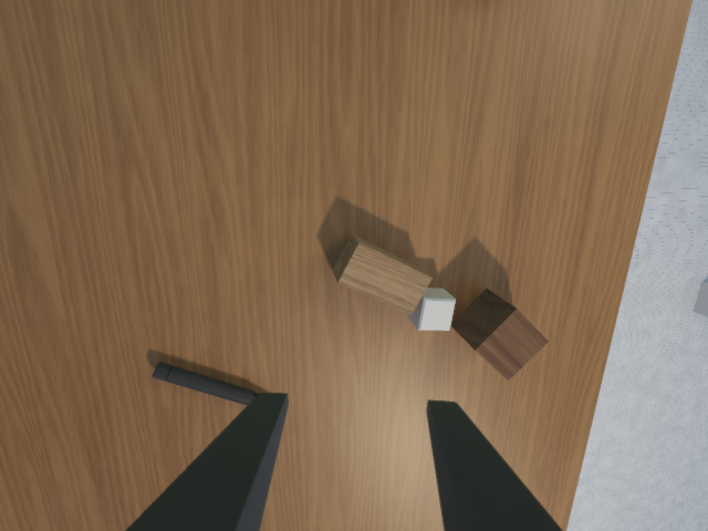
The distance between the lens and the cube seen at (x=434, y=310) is 282 mm.
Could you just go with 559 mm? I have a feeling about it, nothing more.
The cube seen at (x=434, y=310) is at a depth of 282 mm.
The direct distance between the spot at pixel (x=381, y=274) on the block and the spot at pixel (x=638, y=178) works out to 232 mm.
